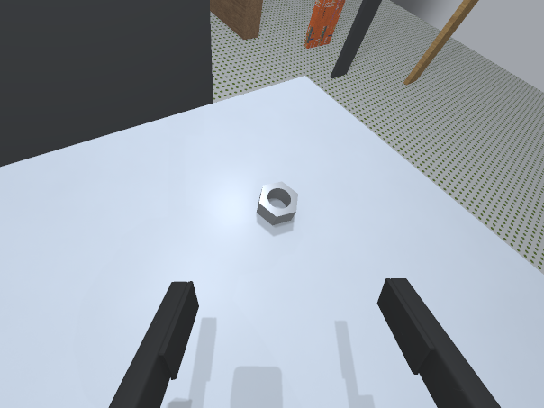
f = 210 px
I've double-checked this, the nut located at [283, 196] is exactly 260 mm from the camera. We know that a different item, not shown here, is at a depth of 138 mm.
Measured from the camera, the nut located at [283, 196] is 260 mm away.
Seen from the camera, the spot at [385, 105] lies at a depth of 2016 mm.
